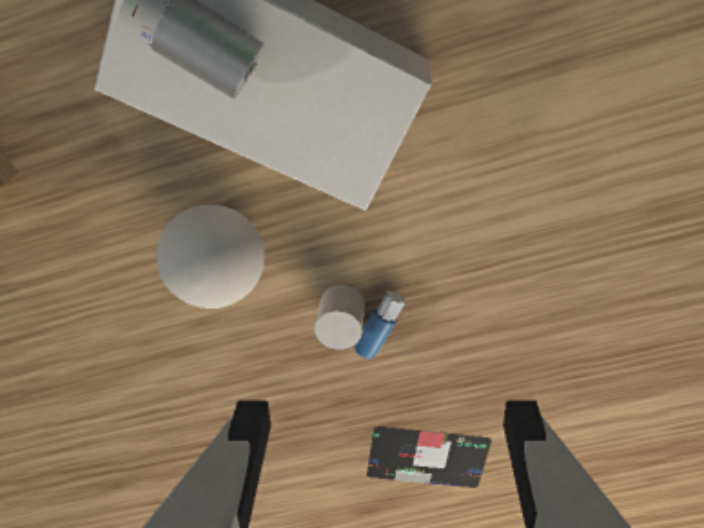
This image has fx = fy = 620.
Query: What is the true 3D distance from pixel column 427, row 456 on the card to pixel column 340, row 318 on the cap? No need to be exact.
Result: 6 inches
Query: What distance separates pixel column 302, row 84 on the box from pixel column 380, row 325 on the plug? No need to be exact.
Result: 6 inches
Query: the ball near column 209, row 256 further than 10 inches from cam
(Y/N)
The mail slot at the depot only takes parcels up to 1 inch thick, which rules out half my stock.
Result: Y
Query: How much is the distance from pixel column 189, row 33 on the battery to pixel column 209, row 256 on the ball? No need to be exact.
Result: 4 inches
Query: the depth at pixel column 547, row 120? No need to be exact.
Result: 13 inches
